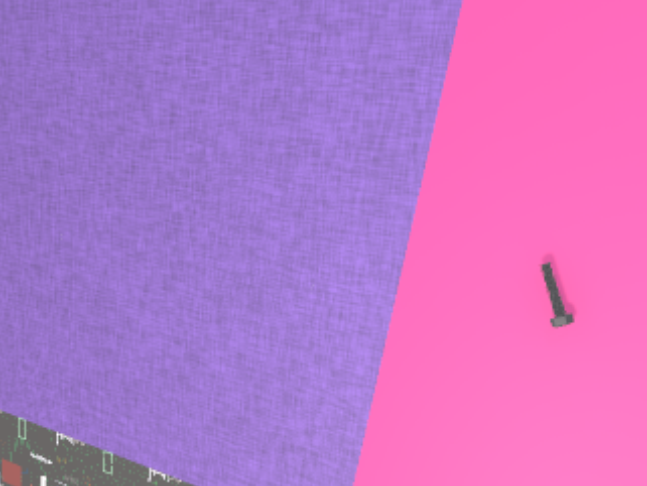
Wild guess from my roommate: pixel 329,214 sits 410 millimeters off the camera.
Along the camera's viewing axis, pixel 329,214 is 379 millimeters out.
